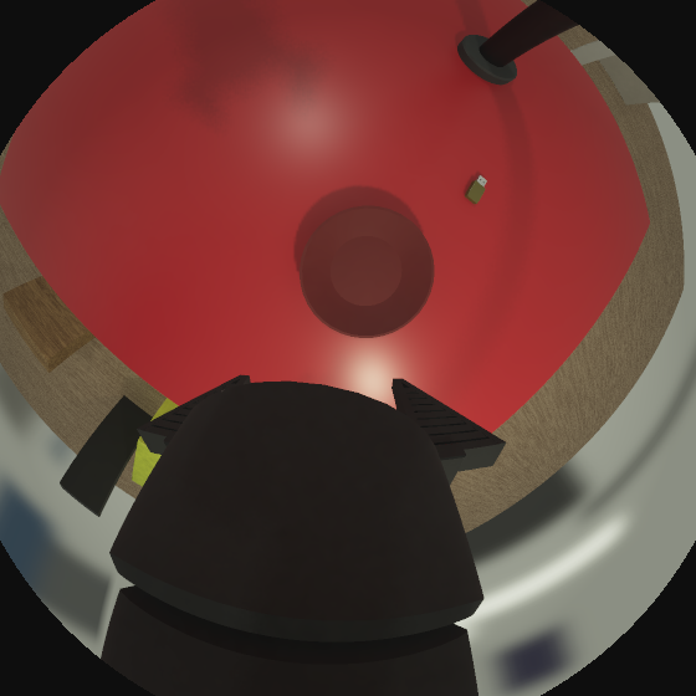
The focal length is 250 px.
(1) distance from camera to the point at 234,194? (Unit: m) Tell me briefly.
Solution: Maybe 0.22 meters.
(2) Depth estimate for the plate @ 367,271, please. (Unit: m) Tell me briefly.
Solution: Roughly 0.272 meters.
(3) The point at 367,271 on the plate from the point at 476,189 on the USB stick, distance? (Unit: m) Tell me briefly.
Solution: roughly 0.173 meters
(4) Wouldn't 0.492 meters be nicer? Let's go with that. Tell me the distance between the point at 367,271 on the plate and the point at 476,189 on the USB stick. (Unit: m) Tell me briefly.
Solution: Estimated: 0.173 meters.
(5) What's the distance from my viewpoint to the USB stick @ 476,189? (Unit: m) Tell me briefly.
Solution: Somewhere near 0.225 meters.
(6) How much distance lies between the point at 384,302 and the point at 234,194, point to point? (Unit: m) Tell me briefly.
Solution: approx 0.22 meters
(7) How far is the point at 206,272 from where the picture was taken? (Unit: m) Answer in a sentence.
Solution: I'd say 0.258 meters.
